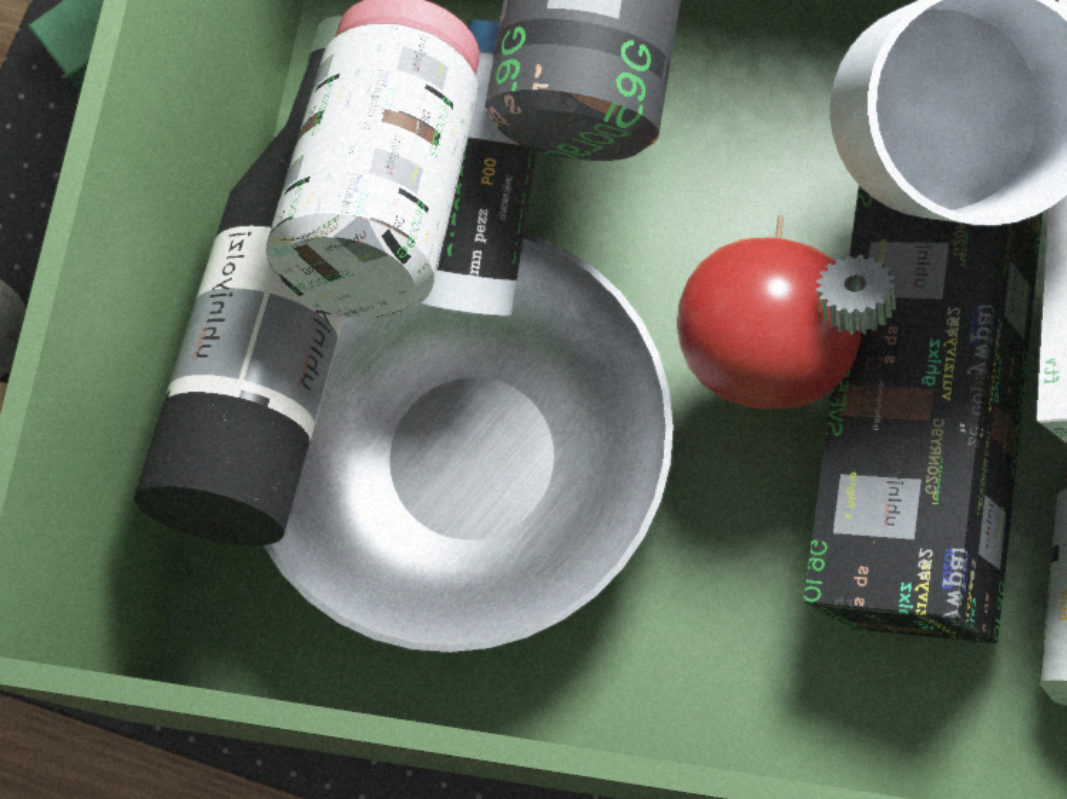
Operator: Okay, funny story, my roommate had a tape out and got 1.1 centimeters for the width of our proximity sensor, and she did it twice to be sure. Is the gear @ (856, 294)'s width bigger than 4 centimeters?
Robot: no
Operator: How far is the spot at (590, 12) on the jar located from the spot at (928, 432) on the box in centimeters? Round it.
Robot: approximately 22 centimeters
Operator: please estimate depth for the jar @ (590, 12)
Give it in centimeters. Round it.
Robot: approximately 77 centimeters
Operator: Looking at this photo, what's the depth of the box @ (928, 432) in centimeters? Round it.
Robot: approximately 82 centimeters
